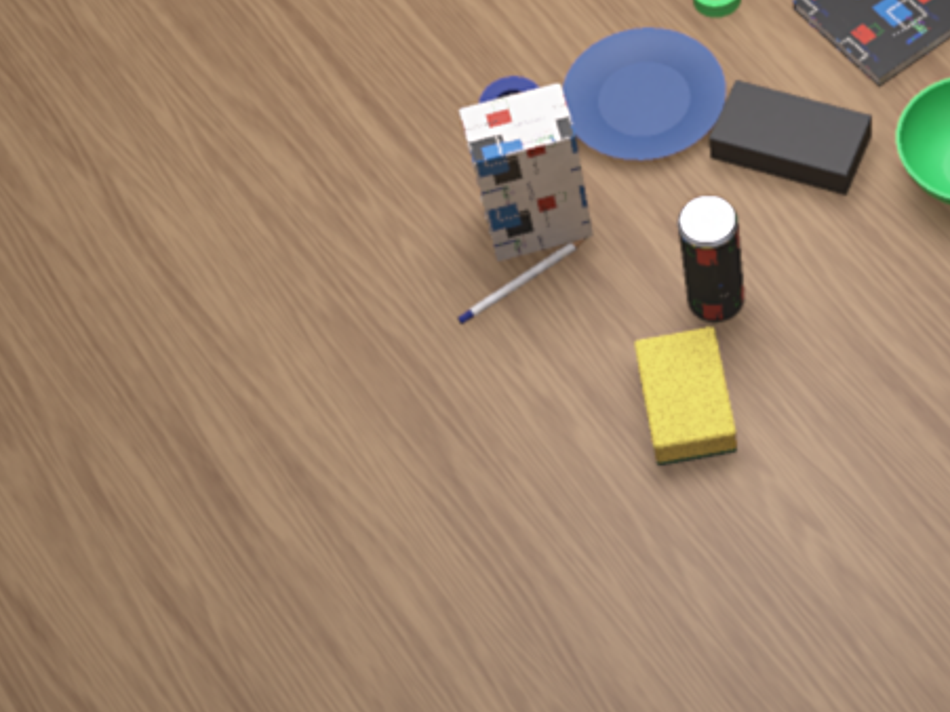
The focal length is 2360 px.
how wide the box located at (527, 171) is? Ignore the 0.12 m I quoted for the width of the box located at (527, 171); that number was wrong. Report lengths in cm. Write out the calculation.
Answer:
Distance from the camera ≈ 211.3 cm
Edge pixels: (479, 184), (577, 159)
Apparent size = √((577 − 479)² + (184 − 159)²) = 101 px
Real size = distance from the camera × apparent size ÷ focal length = 211.3 × 101 ÷ 2360 = 9.0 cm
